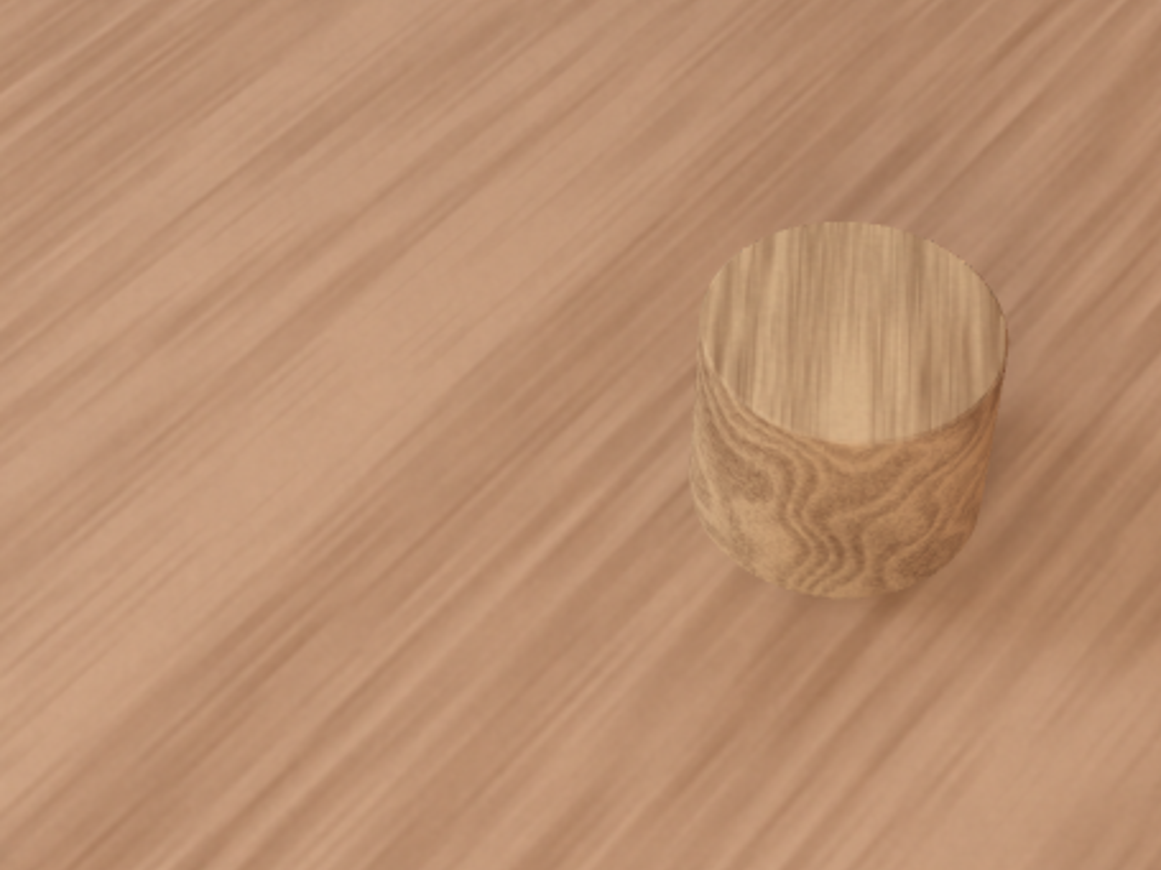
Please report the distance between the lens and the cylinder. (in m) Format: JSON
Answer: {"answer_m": 0.333}
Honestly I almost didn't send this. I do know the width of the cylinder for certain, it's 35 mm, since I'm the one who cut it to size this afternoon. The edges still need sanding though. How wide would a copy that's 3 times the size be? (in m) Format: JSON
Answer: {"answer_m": 0.105}
